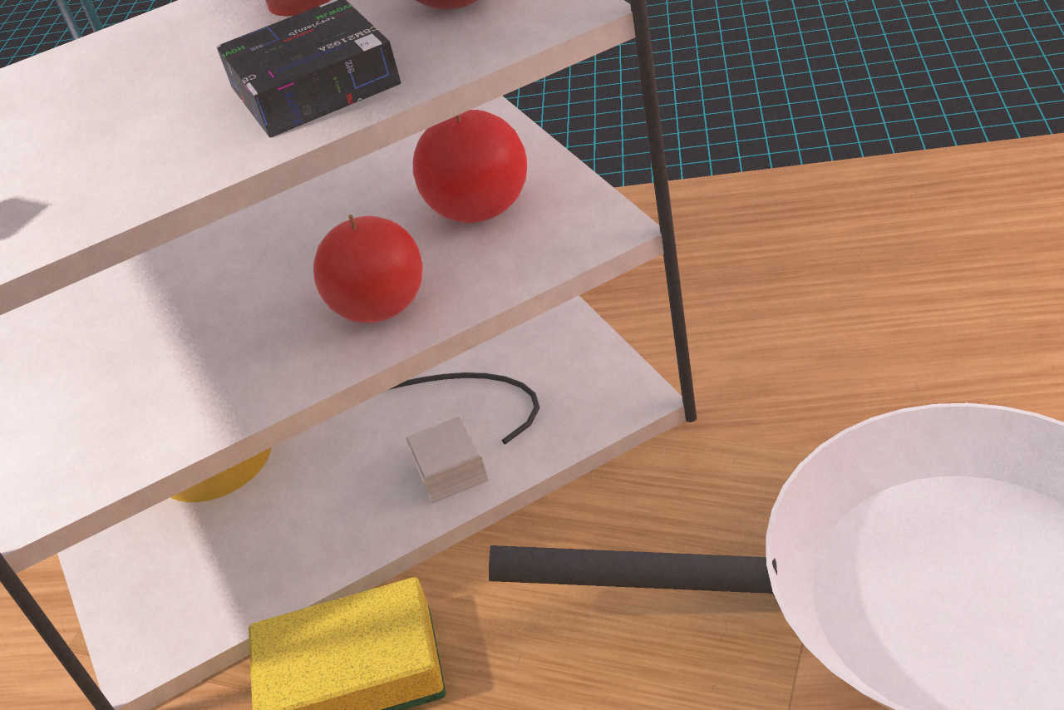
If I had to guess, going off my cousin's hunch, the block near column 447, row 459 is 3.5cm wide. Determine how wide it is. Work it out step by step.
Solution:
Distance ≈ 85.6 cm
Endpoints: (418, 470), (476, 447)
Apparent size = √((476 − 418)² + (470 − 447)²) = 62 px
Focal length ≈ 1240 px
Real size = distance × apparent size ÷ focal length = 85.6 × 62 ÷ 1240 = 4.3 cm
